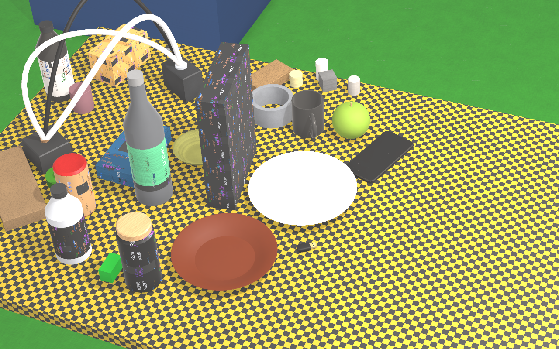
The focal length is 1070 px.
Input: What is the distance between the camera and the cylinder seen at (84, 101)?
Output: 2.35 meters
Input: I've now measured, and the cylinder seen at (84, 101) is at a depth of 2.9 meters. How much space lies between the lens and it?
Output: 2.9 meters
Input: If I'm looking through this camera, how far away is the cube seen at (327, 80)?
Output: 2.93 meters
